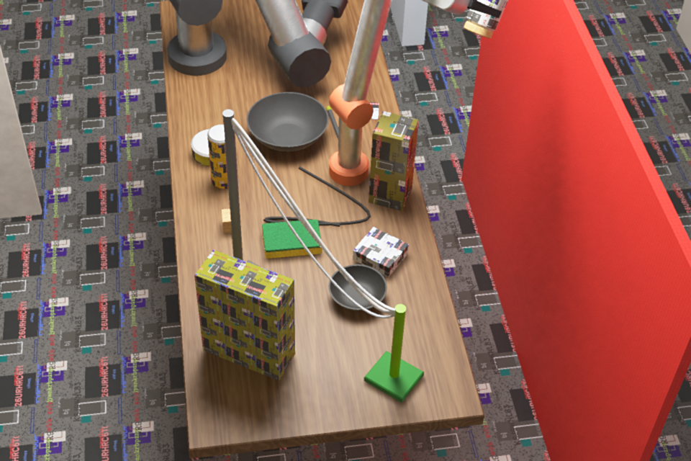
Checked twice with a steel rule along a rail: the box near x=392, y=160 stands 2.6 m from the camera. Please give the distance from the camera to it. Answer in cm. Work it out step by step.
Depth ≈ 260.0 cm (as stated)
No estimate is needed, so the answer is 260.0 cm.
